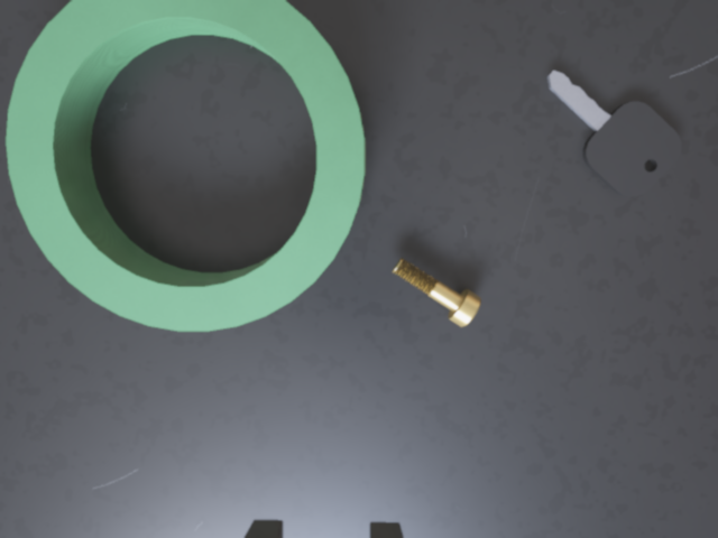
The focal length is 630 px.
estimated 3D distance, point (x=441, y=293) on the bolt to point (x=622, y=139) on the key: 0.073 m
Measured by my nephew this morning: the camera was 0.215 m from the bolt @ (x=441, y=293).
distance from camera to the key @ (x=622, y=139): 0.21 m
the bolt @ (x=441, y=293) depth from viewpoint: 0.215 m
